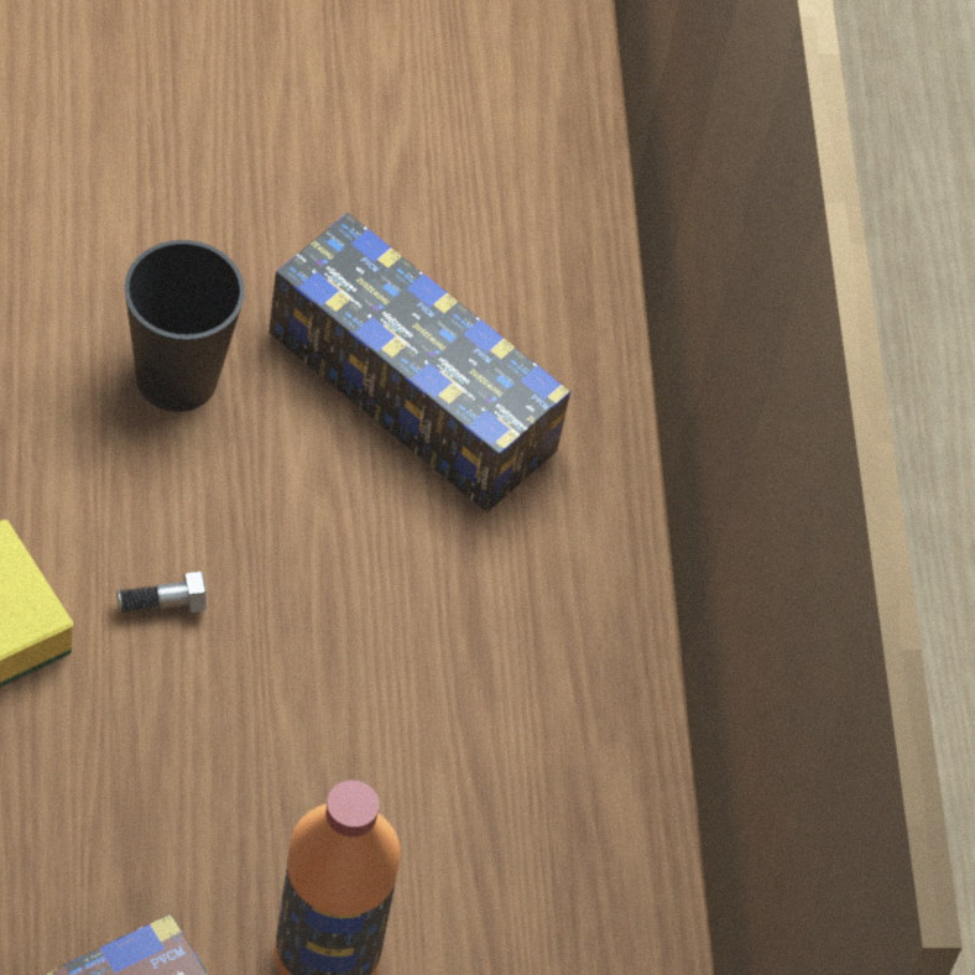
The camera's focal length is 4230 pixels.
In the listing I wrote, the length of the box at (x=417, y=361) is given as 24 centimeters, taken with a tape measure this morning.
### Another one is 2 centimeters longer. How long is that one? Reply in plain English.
It works out to 26 centimeters.

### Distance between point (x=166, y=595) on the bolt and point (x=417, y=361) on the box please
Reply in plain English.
It comes to 25 centimeters.

